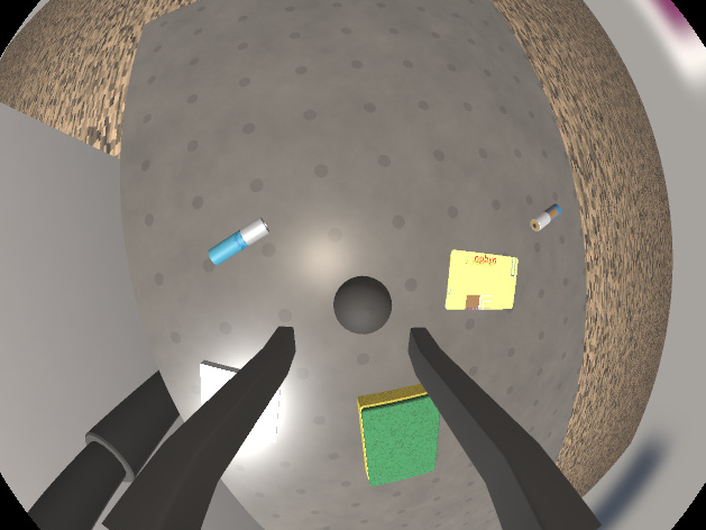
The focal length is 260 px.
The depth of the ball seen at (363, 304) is 165 mm.
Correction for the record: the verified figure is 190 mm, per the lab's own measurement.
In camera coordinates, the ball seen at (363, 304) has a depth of 190 mm.
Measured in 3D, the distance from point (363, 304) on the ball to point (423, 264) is 89 mm.
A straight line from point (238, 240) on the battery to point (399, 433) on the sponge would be 244 mm long.
